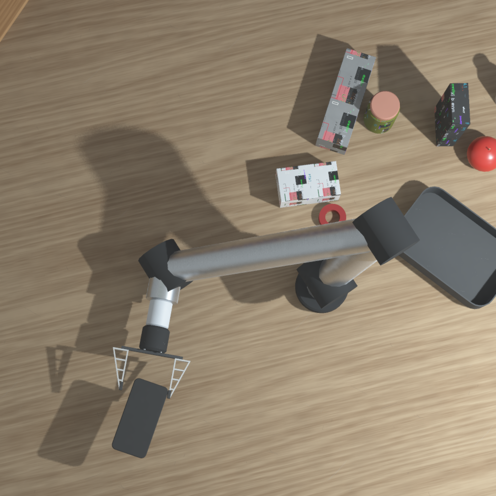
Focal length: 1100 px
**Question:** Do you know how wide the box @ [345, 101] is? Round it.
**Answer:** Just about 7 cm.

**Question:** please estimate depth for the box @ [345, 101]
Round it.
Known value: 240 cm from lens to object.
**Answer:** That's 240 cm.

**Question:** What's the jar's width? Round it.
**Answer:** 7 cm

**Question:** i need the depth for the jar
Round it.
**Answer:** 235 cm.

